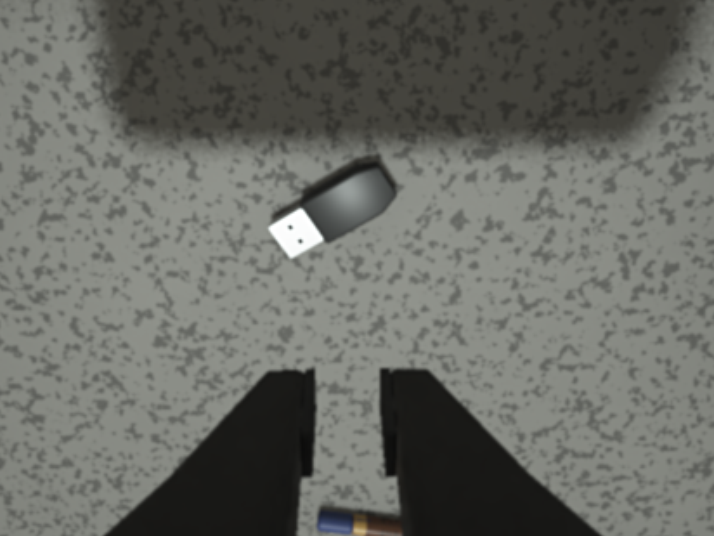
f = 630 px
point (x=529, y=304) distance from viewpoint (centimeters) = 20.3
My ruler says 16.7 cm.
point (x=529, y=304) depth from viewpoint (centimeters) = 16.7
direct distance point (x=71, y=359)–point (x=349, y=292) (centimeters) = 8
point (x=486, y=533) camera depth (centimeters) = 5.7
